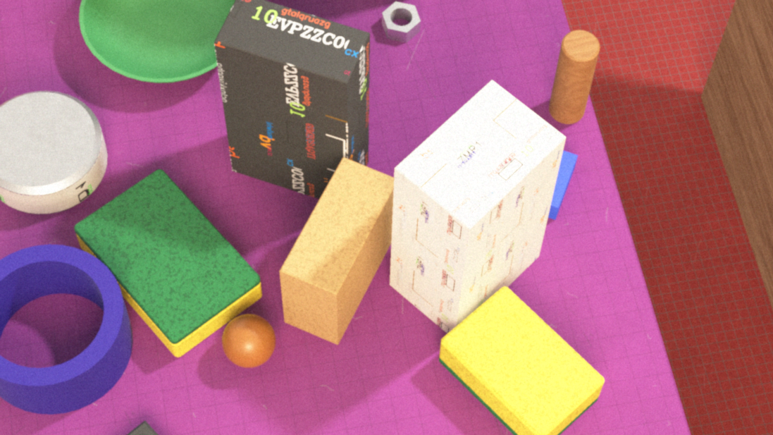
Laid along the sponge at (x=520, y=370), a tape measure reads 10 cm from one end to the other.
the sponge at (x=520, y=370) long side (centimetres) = 10
